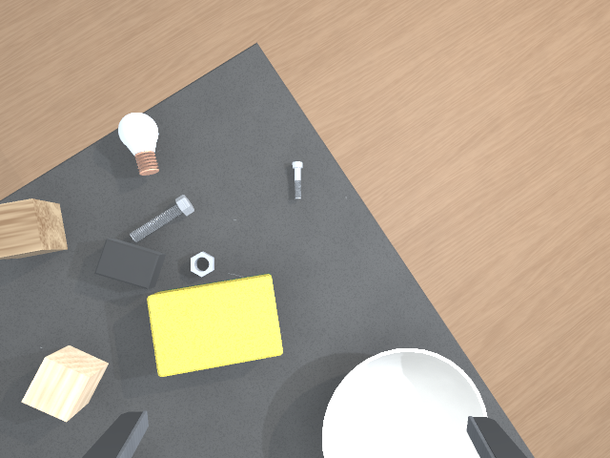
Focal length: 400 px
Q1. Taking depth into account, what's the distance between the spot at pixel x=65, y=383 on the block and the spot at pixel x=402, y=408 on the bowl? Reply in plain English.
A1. Estimated: 11.3 inches.

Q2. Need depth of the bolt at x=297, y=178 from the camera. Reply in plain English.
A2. Close to 14.3 inches.

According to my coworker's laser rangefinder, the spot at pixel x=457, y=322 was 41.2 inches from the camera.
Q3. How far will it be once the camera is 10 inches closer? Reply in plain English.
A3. Going by the figure you gave, it's 31.2 inches.

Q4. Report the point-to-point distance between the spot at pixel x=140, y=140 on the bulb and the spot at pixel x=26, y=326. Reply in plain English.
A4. Straight line: 7.5 inches.

